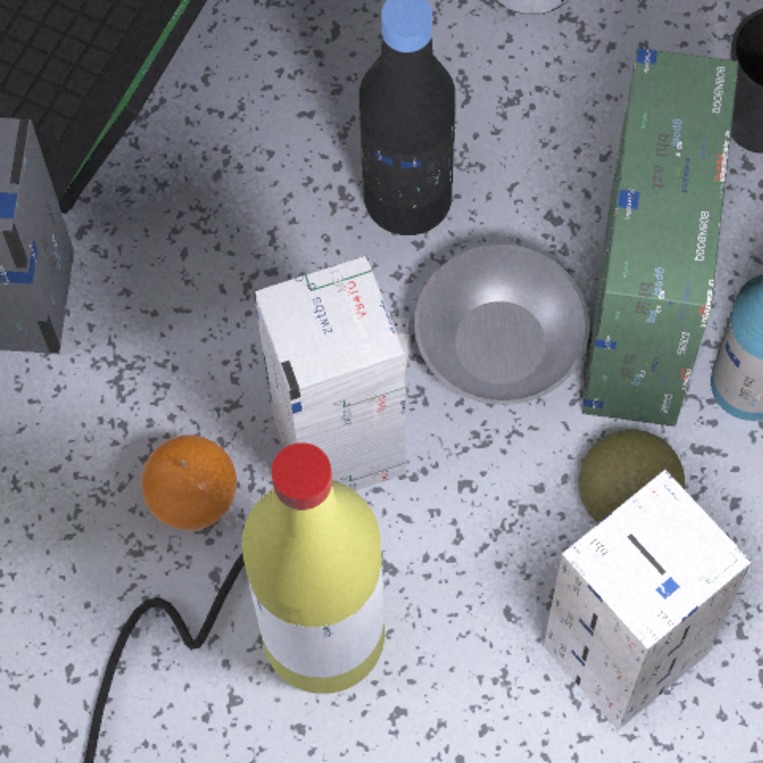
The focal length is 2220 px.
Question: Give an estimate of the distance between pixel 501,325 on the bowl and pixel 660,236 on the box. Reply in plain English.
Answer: Straight-line distance, pixel 501,325 on the bowl to pixel 660,236 on the box: 0.7 ft.

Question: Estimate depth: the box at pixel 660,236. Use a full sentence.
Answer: The camera is separated from the box at pixel 660,236 by 4.2 ft.

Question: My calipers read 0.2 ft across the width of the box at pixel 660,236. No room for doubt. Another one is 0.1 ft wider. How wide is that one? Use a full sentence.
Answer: That comes to 0.3 ft.

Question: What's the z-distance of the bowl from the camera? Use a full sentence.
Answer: The depth of the bowl is 4.5 ft.

